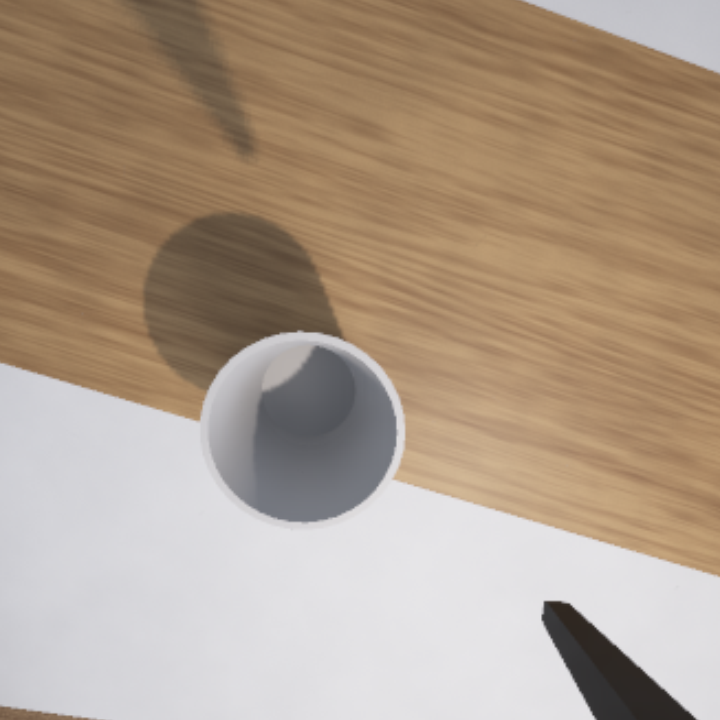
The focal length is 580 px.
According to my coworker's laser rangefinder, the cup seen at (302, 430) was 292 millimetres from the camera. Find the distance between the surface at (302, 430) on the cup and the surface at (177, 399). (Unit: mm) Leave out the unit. 66
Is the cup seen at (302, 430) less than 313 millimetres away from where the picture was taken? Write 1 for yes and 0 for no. 1
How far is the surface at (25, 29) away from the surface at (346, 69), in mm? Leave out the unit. 144
